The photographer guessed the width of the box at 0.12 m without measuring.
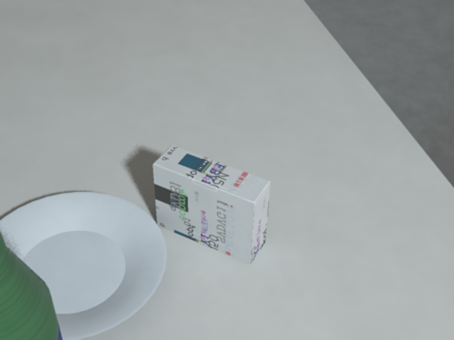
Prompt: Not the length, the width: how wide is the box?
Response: 0.097 m

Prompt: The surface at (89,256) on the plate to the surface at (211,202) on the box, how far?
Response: 0.112 m

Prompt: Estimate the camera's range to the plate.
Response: 0.539 m

